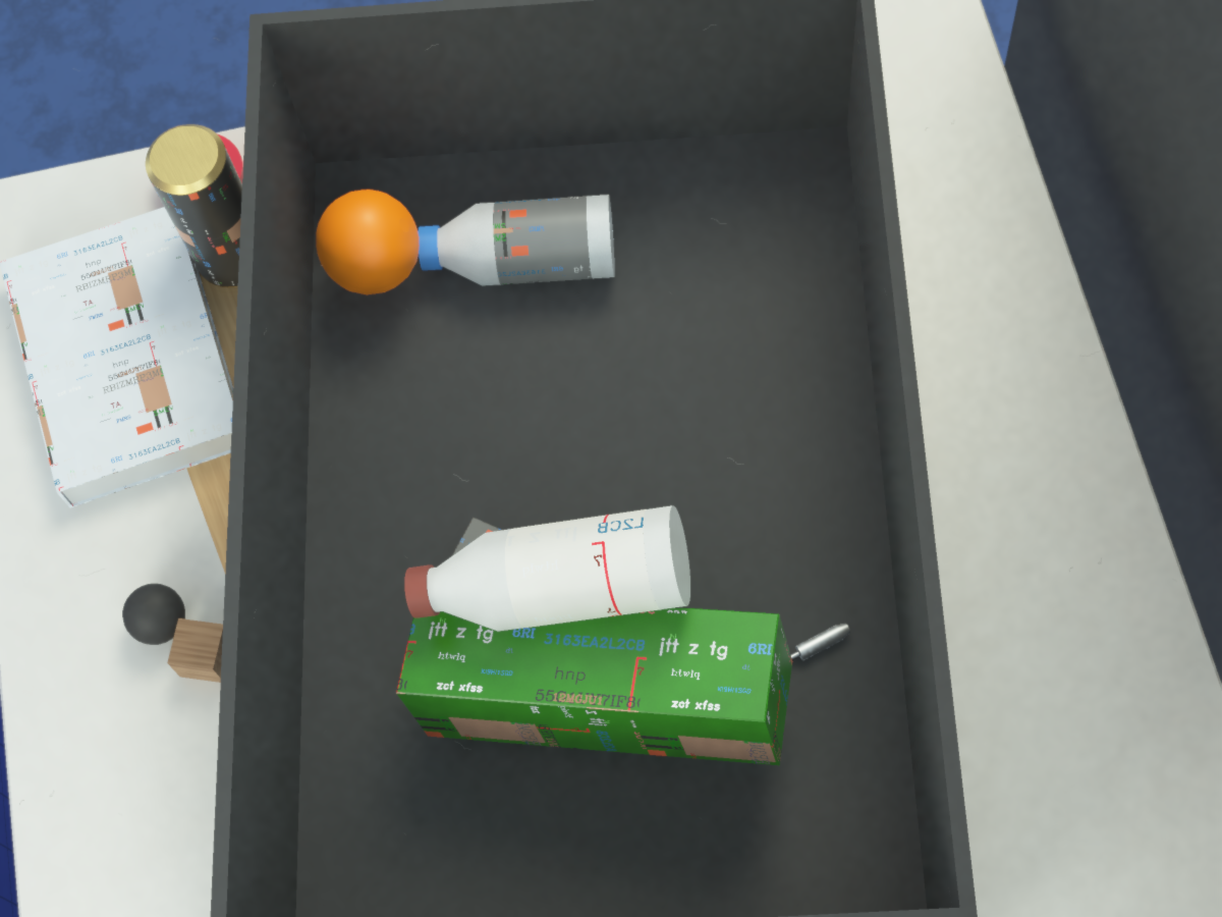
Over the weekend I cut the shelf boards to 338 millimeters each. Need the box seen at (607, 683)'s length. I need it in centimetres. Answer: Approximately 22.8 cm
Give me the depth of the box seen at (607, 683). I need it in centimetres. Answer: Approximately 111.9 cm
